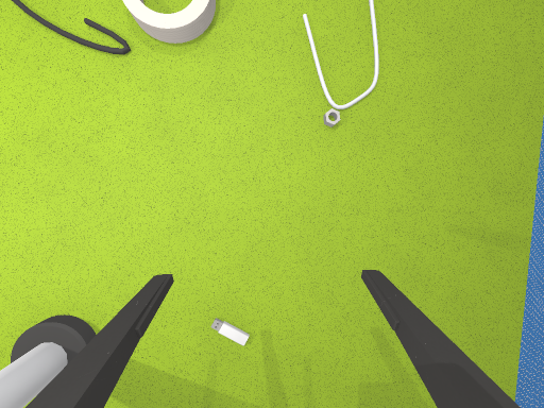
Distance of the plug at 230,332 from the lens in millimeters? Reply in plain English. Its depth is about 282 millimeters.
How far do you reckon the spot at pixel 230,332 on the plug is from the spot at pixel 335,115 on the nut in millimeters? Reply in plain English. ~326 millimeters
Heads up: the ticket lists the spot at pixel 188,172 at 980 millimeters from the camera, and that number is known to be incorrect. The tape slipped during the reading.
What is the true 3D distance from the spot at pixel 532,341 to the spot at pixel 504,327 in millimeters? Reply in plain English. It's about 1200 millimeters.
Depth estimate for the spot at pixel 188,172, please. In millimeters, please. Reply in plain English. Looks like 283 millimeters.
